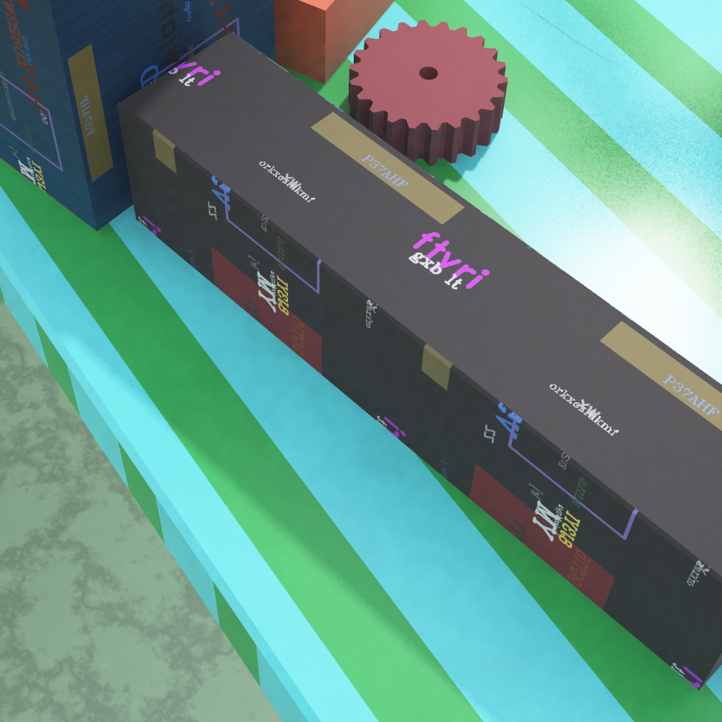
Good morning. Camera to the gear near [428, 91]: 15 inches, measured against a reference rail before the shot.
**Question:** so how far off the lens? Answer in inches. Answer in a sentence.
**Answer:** It's 15 inches away.

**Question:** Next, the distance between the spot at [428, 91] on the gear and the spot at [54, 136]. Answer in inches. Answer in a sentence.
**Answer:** It comes to 4.2 inches.

